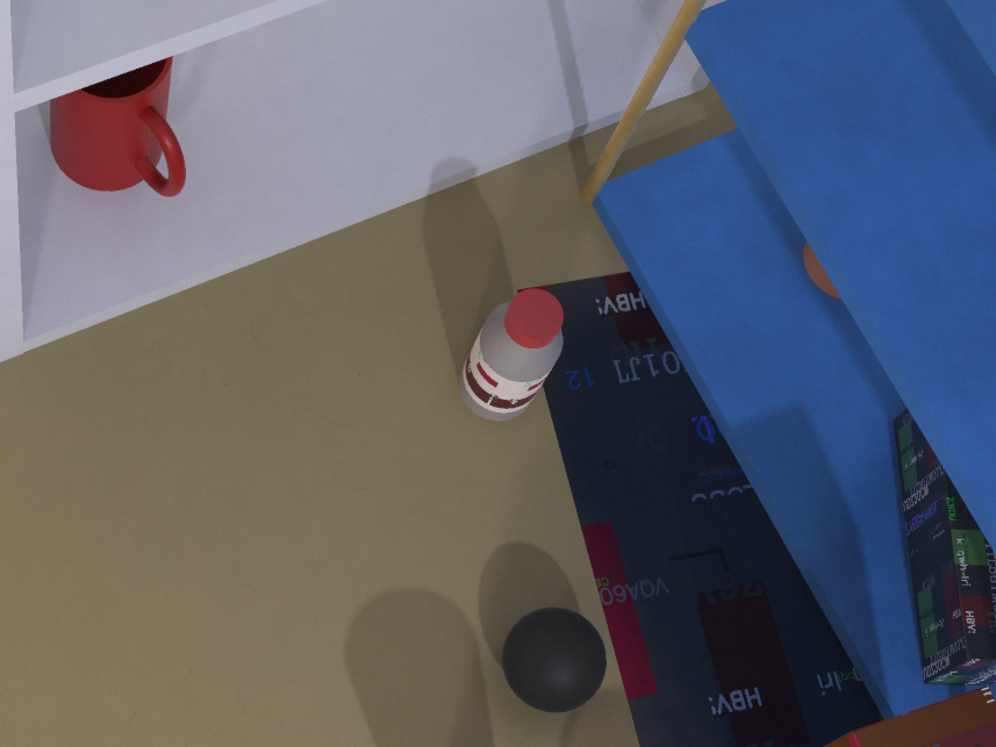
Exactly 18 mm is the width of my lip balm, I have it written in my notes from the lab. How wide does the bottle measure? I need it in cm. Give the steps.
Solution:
Depth ≈ 117.4 cm
Opposite edges: (479, 334), (548, 373)
Size in the image = √((548 - 479)² + (373 - 334)²) = 79 px
Focal length ≈ 2130 px
Real size = depth × size in the image / focal length = 117.4 × 79 / 2130 = 4.4 cm
